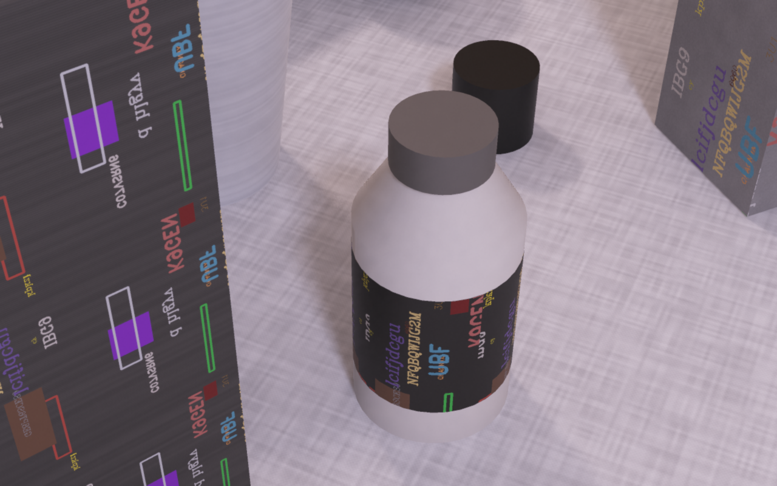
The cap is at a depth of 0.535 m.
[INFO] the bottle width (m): 0.055
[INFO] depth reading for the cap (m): 0.535
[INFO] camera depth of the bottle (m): 0.383
